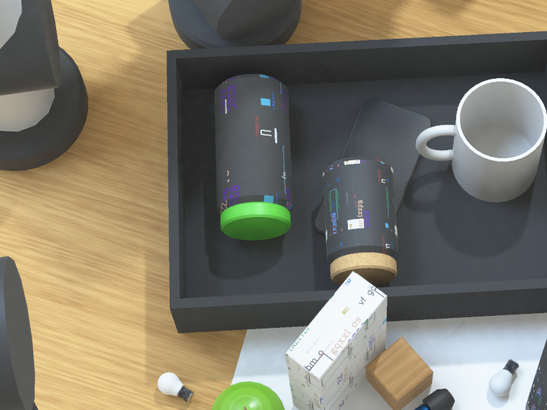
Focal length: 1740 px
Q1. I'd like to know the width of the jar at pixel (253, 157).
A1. The jar at pixel (253, 157) measures 0.07 metres across.

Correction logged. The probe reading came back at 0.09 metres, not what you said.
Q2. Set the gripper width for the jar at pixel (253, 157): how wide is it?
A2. In reality, the jar at pixel (253, 157) is 0.09 metres wide.

